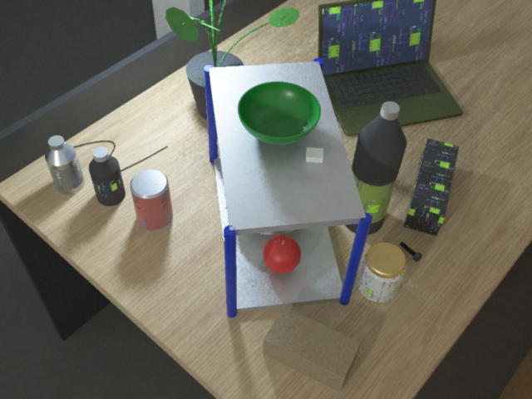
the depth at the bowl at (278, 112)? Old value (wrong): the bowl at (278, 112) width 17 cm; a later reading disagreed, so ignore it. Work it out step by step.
Actual span ≈ 14.2 cm
Opposite edges: (238, 113), (320, 113)
Span in the image = 320 − 238 = 82 px
Focal length ≈ 610 px
Distance from the camera = focal length × actual span ÷ span in the image = 610 × 14.2 ÷ 82 = 105.6 cm
